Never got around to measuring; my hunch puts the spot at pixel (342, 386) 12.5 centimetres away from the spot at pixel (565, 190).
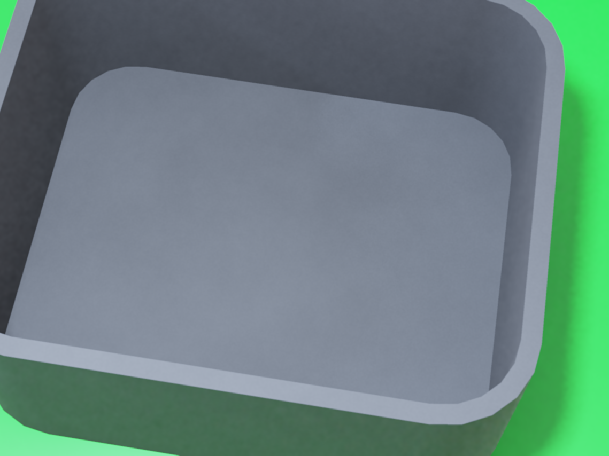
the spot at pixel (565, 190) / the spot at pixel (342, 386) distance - 11.6 centimetres
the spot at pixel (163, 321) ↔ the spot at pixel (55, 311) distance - 3.9 centimetres
